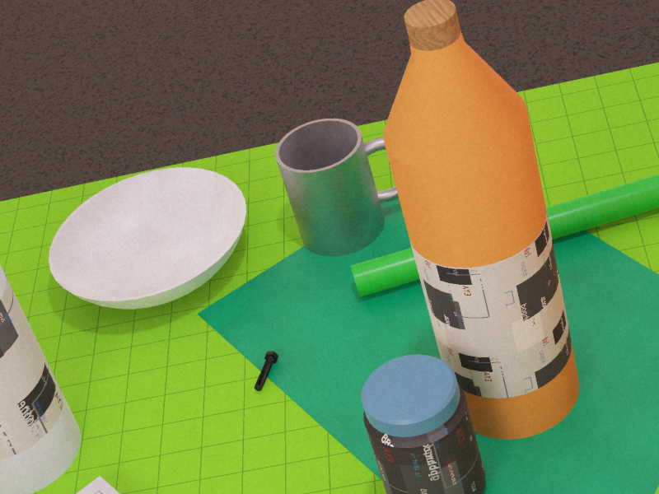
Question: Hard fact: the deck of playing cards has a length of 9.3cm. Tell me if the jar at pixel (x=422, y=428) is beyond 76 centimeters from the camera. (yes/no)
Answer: yes

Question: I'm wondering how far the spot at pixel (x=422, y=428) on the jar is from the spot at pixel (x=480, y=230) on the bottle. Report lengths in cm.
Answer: approx 12.6 centimeters

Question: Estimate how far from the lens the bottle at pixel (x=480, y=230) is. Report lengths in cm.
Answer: I'd say 93.5 centimeters.

